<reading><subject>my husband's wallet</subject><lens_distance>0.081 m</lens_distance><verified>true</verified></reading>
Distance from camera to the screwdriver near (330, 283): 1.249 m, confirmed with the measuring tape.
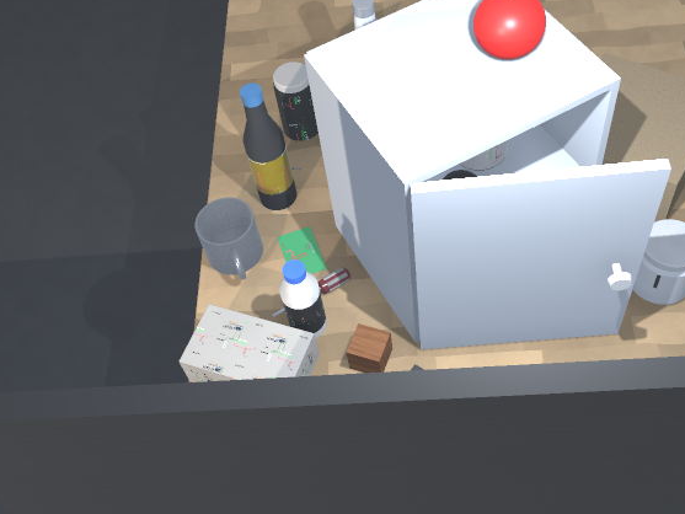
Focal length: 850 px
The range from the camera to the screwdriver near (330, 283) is 1.249 m.
